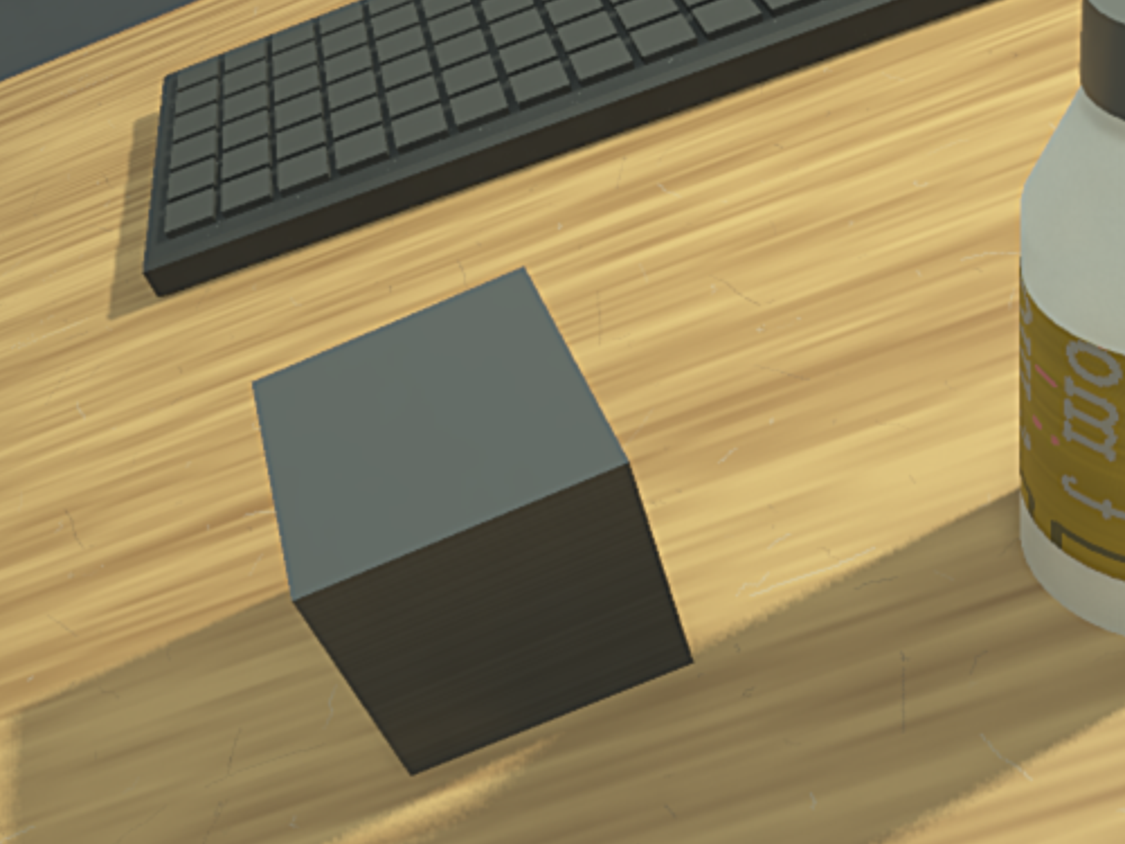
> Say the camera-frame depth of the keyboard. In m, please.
Maybe 0.363 m.
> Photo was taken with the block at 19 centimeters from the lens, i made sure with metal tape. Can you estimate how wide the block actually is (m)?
0.058 m
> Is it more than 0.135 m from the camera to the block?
yes
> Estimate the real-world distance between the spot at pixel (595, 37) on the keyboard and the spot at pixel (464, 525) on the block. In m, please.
Straight line: 0.226 m.
